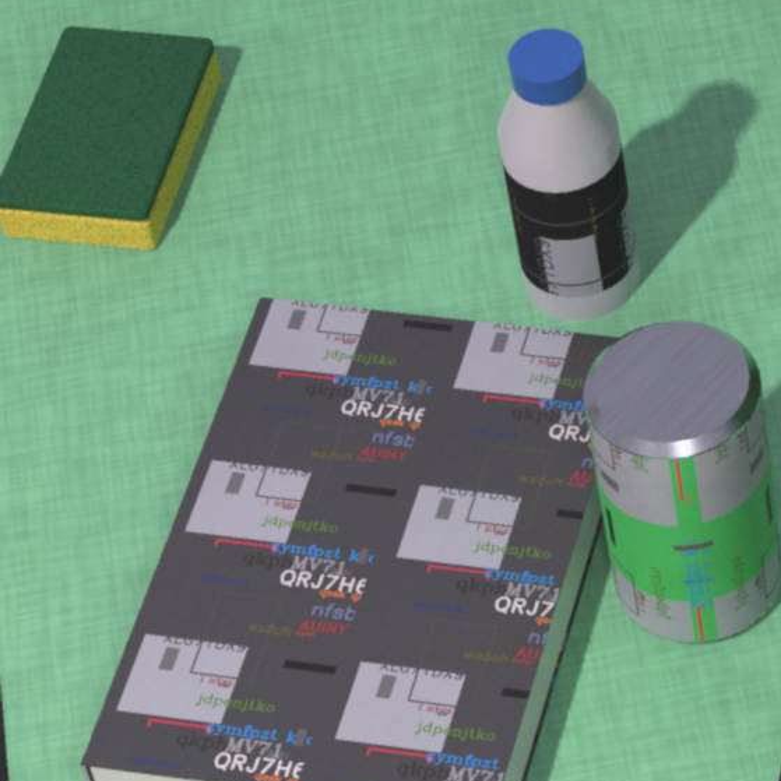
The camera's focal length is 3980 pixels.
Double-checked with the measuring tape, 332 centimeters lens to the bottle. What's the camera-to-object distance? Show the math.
Distance from the camera = 332.0 cm (given)
So the depth is 332.0 cm.
